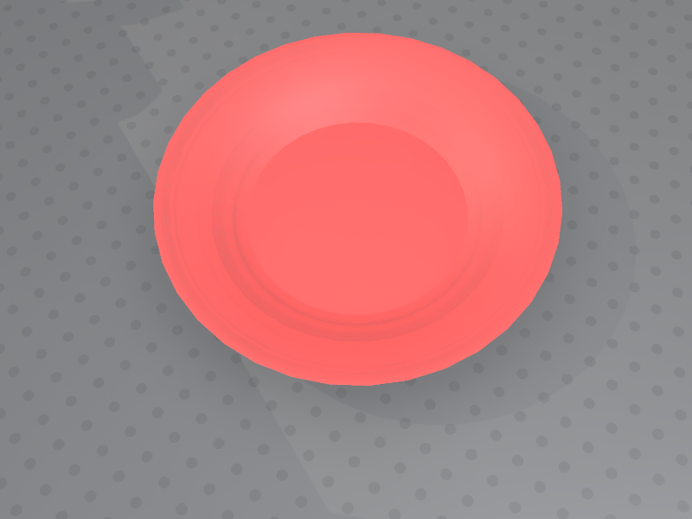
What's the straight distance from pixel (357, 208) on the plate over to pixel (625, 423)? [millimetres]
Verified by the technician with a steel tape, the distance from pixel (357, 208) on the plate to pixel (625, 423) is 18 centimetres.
180 mm
